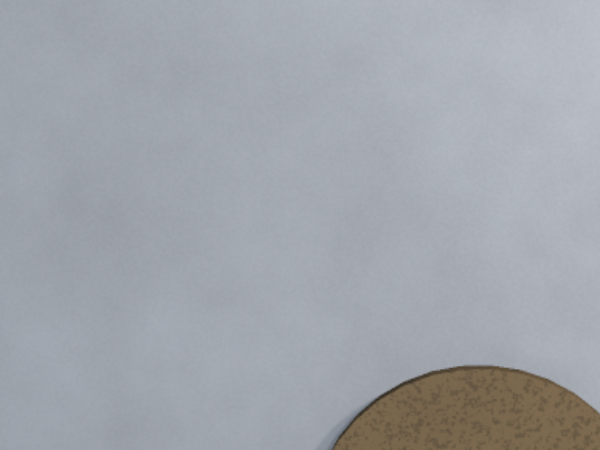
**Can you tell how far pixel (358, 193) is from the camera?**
10.3 inches

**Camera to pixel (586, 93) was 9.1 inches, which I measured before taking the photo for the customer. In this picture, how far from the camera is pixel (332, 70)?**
9.4 inches

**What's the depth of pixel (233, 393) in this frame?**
9.9 inches

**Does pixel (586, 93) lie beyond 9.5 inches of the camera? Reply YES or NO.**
NO

